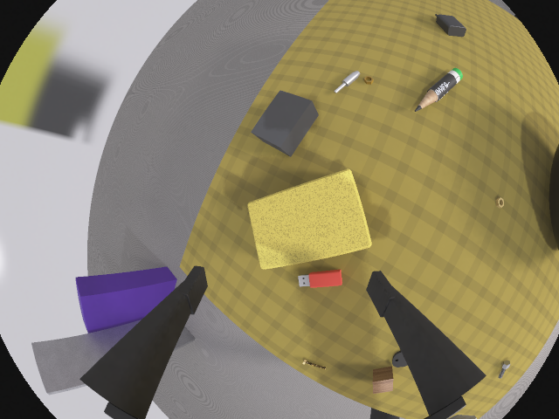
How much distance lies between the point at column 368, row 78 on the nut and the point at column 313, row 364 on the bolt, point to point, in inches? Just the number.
13.5
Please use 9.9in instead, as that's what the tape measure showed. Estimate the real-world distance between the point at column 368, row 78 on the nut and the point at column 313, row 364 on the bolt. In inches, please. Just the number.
9.9
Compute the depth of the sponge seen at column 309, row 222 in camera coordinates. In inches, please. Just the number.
4.5
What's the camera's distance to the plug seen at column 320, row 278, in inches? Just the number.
5
